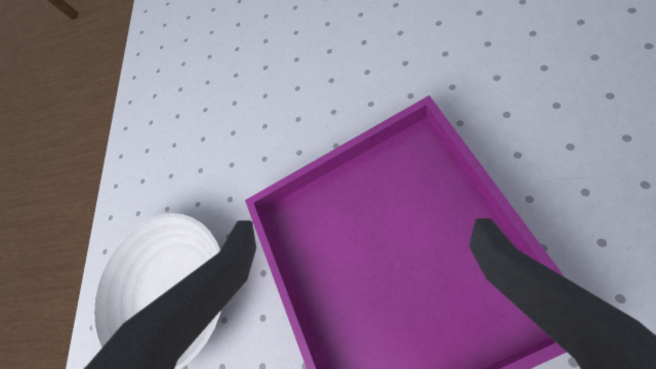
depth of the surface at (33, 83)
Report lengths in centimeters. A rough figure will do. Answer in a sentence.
The surface at (33, 83) sits 201 centimeters from the camera.

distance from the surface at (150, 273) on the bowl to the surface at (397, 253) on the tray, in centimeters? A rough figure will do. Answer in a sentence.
Measured in 3D, the distance from the surface at (150, 273) on the bowl to the surface at (397, 253) on the tray is 20 centimeters.

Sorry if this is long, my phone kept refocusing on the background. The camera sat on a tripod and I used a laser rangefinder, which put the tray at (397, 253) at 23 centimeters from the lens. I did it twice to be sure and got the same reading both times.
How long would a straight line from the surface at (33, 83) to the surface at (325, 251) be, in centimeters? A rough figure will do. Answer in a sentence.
The 3D distance between the surface at (33, 83) and the surface at (325, 251) comes to 254 centimeters.

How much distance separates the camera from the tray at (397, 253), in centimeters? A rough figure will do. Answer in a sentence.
The scene depth at the tray at (397, 253) is 23 centimeters.

